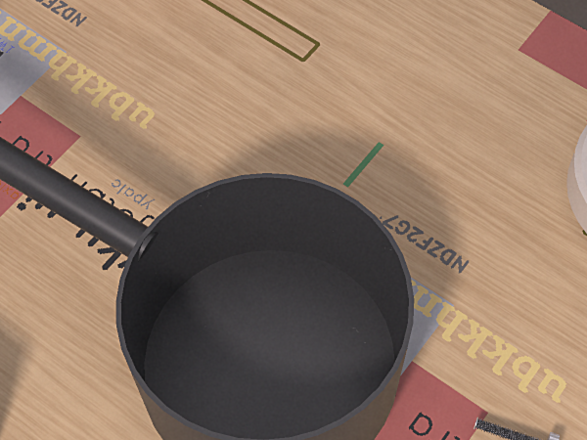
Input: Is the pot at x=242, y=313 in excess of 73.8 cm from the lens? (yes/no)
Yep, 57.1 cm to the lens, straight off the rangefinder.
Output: no
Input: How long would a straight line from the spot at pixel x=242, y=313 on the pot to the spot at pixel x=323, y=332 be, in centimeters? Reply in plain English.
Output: I get 3.9 cm.
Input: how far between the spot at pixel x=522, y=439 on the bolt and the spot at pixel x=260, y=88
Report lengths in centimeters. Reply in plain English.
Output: 22.6 cm
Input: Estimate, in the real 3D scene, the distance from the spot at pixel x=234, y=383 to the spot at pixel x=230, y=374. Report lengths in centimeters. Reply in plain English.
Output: 0.5 cm
